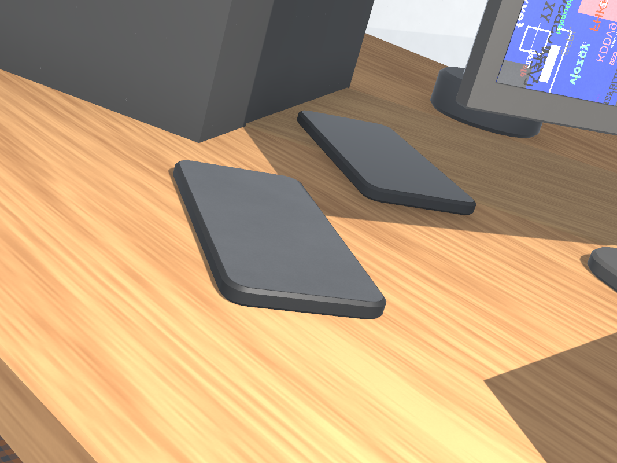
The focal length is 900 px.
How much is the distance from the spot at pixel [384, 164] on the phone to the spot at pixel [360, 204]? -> 61 millimeters
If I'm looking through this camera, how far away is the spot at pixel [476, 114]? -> 781 millimeters
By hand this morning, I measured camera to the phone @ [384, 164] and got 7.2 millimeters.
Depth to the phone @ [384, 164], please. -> About 554 millimeters, going by the photo. Is 7.2 millimeters a typo?
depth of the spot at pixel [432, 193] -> 524 millimeters
